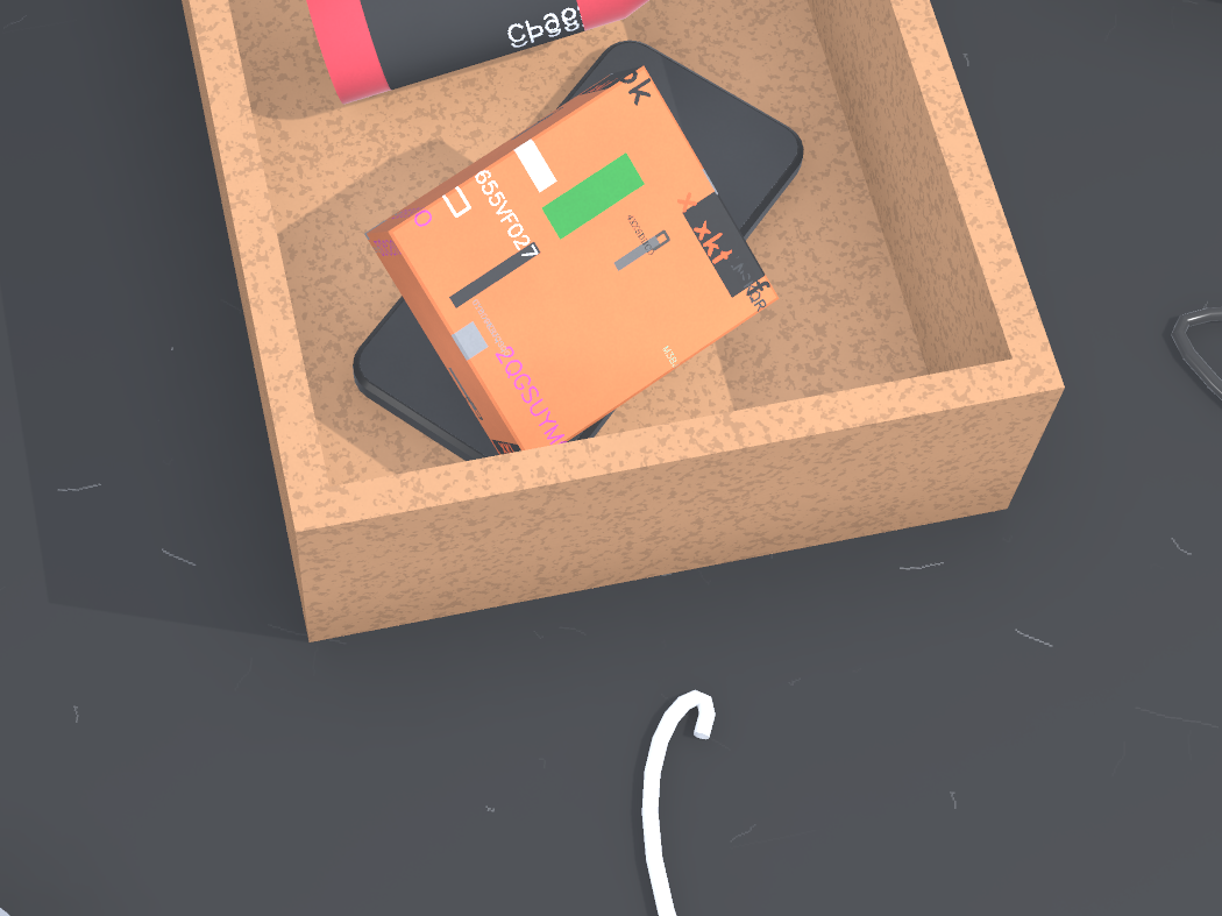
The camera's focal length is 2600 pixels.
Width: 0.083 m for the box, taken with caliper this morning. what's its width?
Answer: 0.083 m
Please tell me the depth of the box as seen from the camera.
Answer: 0.662 m
